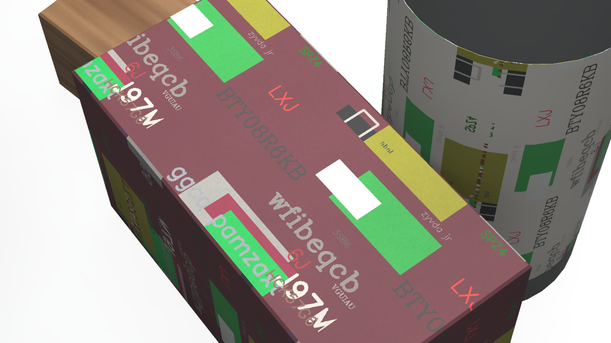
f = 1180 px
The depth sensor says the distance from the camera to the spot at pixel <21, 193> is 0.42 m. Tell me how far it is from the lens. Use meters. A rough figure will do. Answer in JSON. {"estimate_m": 0.42}
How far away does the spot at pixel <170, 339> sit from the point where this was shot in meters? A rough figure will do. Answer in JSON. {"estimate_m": 0.39}
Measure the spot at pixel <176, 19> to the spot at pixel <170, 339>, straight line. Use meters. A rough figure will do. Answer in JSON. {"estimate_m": 0.11}
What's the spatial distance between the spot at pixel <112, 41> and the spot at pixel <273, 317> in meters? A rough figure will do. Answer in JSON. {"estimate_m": 0.14}
